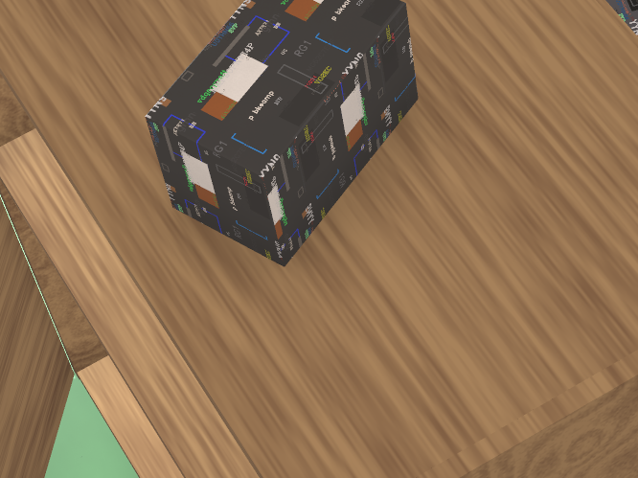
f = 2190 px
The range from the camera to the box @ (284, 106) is 99.4 centimetres.
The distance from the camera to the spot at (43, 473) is 166.8 centimetres.
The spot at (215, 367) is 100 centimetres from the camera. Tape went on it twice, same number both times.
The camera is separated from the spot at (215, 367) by 100 centimetres.
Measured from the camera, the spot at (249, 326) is 101 centimetres away.
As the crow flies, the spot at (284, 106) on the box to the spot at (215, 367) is 12.3 centimetres.
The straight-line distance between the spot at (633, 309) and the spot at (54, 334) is 73.5 centimetres.
